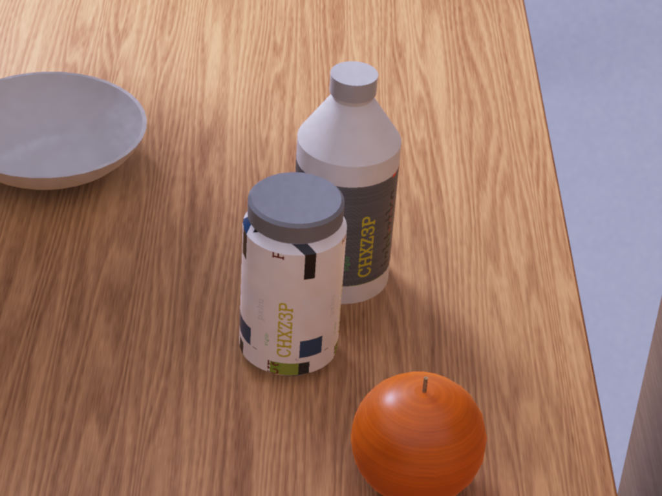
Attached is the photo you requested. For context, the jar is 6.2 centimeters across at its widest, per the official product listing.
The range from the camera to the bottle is 105.5 centimeters.
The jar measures 6.2 centimeters across.
